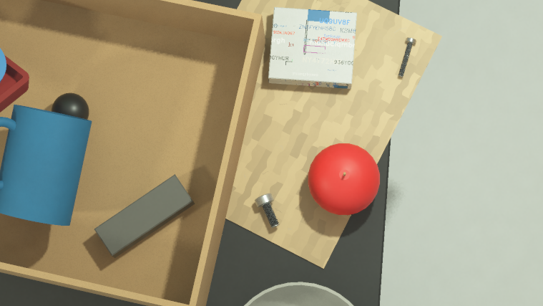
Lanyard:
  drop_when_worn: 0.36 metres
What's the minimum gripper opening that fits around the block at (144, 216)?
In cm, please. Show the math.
Distance from the camera ≈ 159.7 cm
Edge pixels: (134, 202), (154, 231)
Size in the image = √((154 − 134)² + (231 − 202)²) = 35 px
Focal length ≈ 1550 px
Actual size = distance from the camera × size in the image ÷ focal length = 159.7 × 35 ÷ 1550 = 3.6 cm
